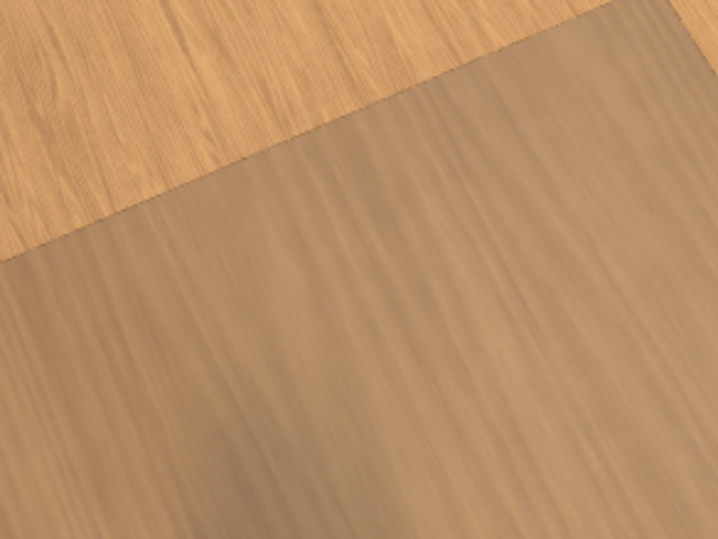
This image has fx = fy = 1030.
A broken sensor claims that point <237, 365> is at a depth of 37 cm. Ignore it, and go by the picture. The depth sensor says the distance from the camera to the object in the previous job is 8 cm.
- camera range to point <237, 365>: 42.9 cm
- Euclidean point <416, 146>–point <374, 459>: 14 cm
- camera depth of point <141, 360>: 43.6 cm
